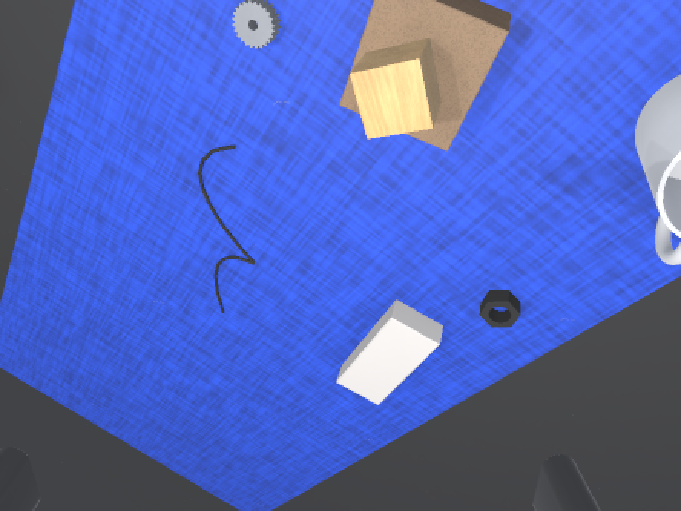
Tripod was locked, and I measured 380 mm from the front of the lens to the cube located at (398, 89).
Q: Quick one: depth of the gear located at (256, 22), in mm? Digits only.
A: 472
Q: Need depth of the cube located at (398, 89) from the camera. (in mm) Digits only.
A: 380
